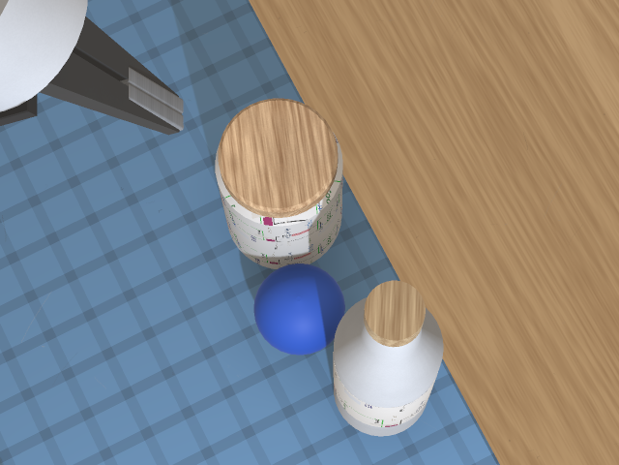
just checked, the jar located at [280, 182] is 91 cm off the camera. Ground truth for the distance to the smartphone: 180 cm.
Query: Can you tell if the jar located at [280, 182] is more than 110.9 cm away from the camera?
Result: no
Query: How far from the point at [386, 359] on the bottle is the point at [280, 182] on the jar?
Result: approximately 13.4 cm
